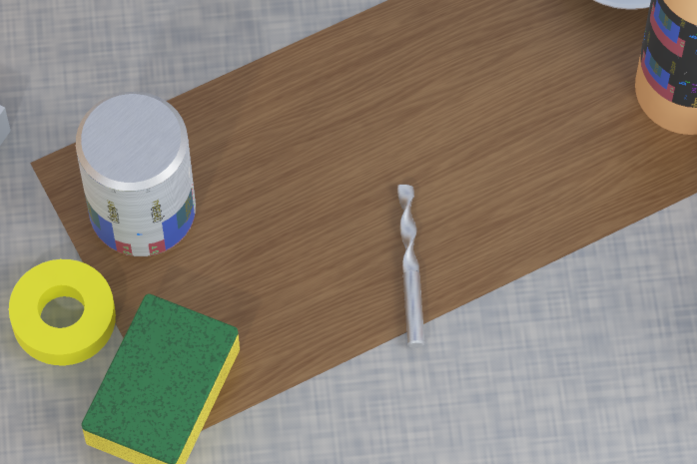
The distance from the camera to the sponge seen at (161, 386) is 1.83 m.
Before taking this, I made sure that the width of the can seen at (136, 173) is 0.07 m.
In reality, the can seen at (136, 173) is 0.07 m wide.
